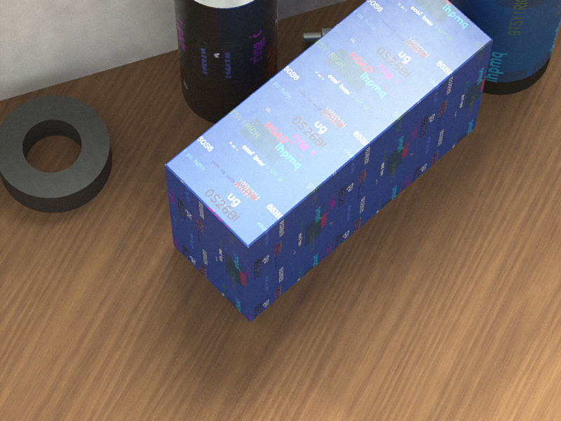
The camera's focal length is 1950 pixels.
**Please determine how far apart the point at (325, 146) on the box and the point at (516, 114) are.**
163 mm or so.

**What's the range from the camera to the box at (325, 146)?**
Looks like 962 mm.

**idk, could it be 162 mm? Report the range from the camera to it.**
962 mm.

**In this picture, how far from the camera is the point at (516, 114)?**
That's 1082 mm.

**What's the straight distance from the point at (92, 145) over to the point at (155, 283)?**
I'd say 82 mm.

